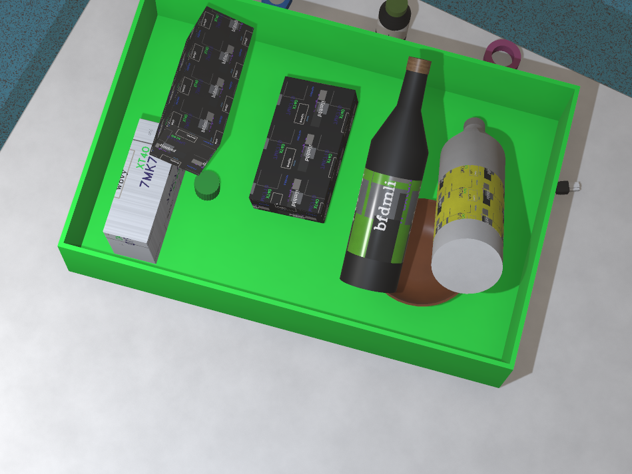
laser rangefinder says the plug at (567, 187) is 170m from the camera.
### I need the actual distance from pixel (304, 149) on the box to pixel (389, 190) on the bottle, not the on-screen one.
Around 0.2m.

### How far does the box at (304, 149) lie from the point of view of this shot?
2.1m.

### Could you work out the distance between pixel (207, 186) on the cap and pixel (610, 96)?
Looks like 0.6m.

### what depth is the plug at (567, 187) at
About 2.1m, going by the photo. Is 170m a typo?

